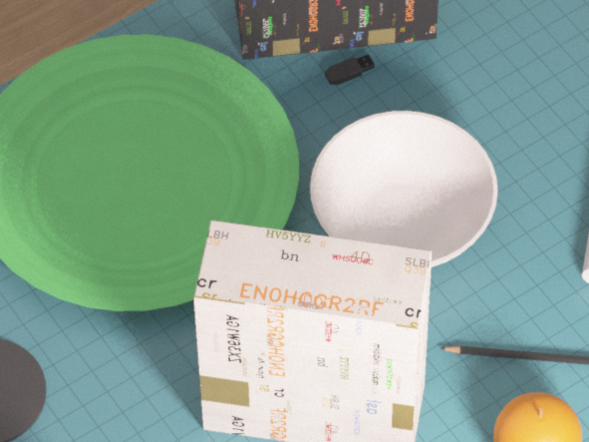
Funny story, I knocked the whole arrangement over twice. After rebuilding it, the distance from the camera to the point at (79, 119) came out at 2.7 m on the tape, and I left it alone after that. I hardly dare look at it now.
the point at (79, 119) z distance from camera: 2.7 m
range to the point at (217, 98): 2.7 m
